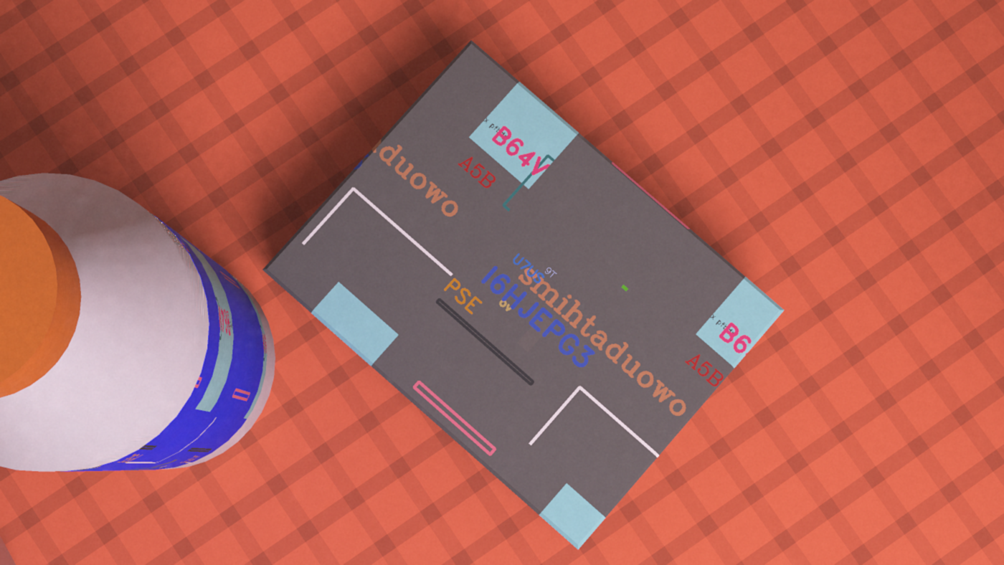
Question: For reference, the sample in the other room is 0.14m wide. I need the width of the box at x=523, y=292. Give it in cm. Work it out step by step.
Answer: Distance from the camera ≈ 34.1 cm
Endpoints: (365, 157), (681, 429)
Size in the image = √((681 - 365)² + (429 - 157)²) = 417 px
Focal length ≈ 1530 px
True size = distance from the camera · size in the image / focal length = 34.1 · 417 / 1530 = 9.3 cm
